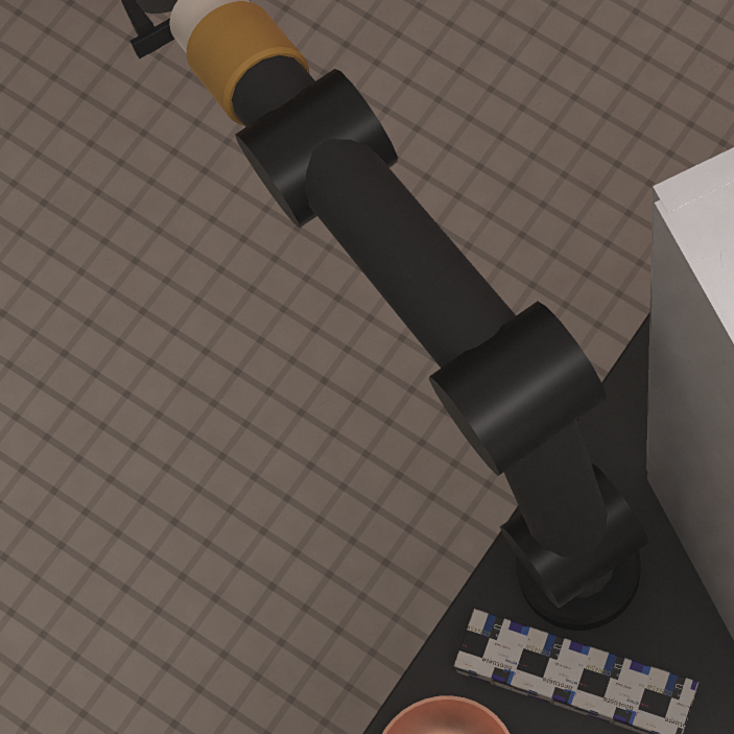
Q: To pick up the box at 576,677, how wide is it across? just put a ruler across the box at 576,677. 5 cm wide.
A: 5 cm
